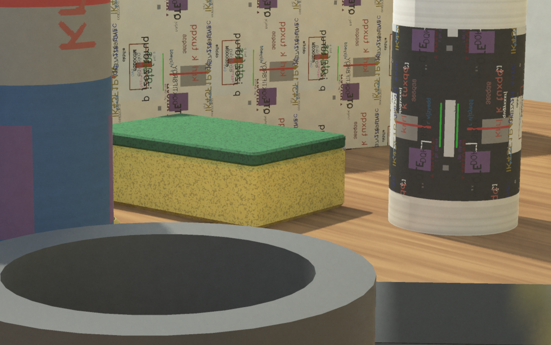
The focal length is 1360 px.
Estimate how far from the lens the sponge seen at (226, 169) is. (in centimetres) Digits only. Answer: 58.5
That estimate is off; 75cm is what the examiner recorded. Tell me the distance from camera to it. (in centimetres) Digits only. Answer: 75
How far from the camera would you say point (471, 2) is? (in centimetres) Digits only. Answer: 71.6
